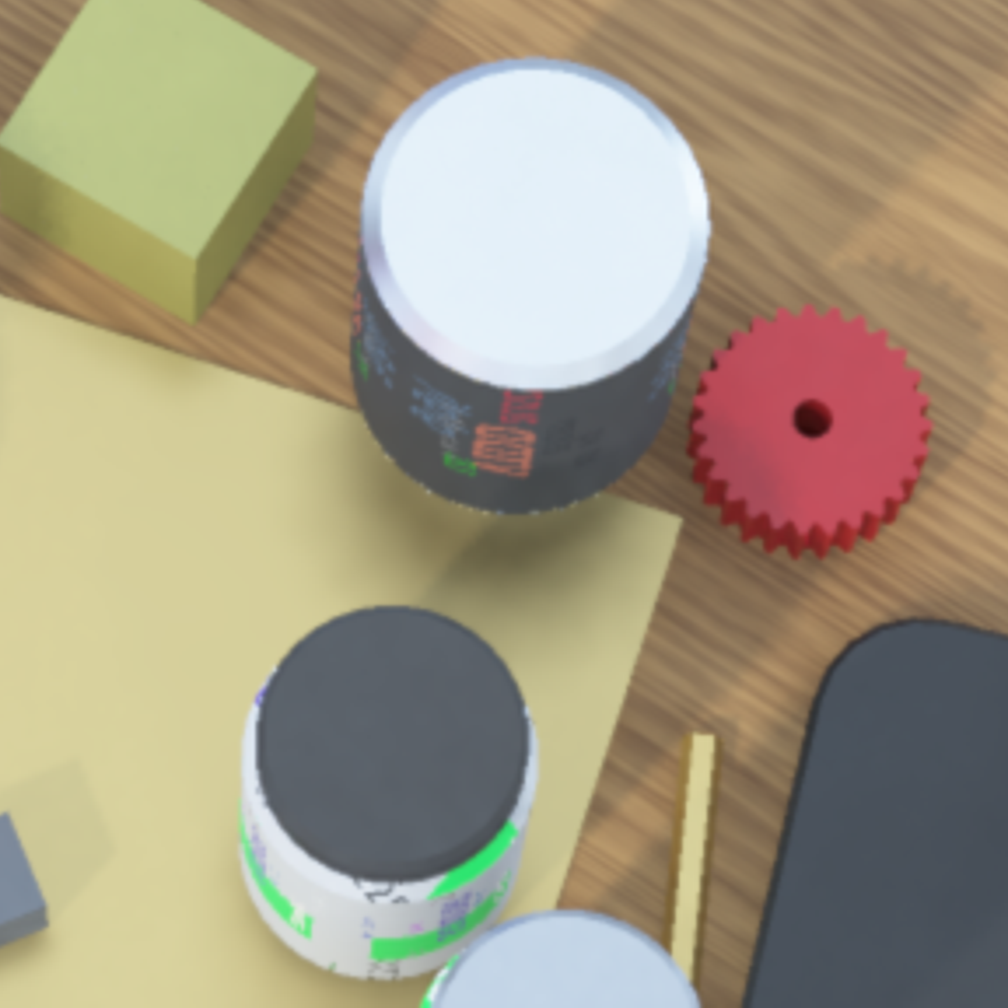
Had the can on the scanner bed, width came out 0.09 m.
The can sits 1.97 m from the camera.
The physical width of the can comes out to 0.09 m.
